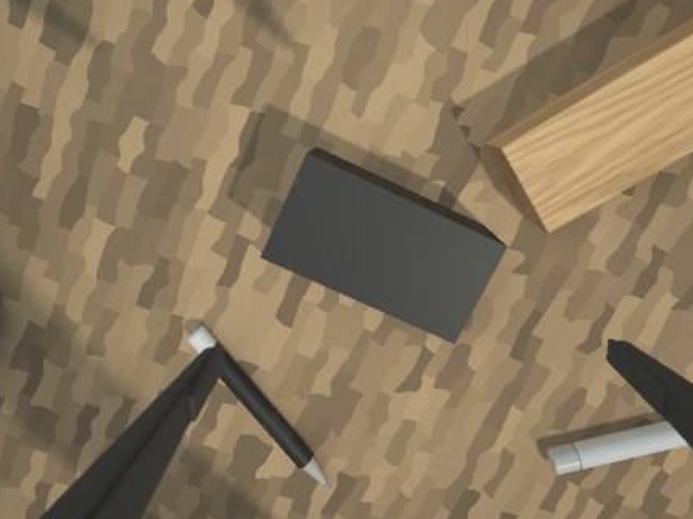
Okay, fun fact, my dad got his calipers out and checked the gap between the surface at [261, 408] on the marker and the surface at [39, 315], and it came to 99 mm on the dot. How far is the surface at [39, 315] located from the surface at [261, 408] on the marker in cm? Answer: 9.9 cm.
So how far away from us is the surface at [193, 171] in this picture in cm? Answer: 18.7 cm.
